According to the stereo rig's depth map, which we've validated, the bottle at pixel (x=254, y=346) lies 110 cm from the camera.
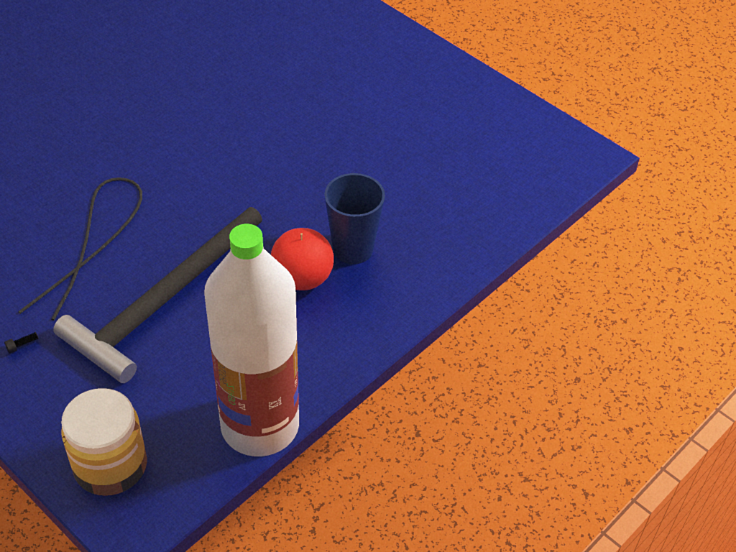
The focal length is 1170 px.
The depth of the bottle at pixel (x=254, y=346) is 110 cm.
